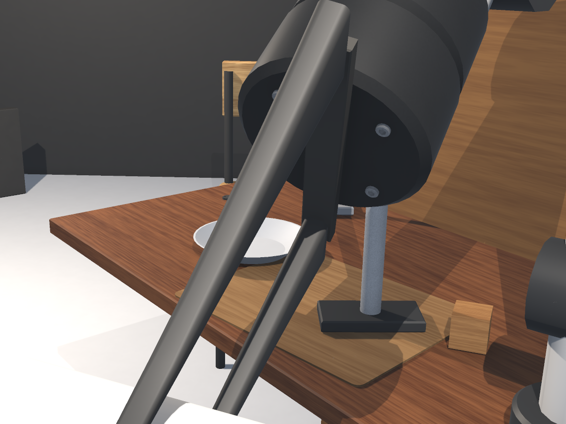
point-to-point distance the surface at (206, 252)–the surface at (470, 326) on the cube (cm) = 72
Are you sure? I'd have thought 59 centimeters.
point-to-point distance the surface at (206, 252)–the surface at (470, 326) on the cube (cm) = 72
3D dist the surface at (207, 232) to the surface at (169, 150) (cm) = 303
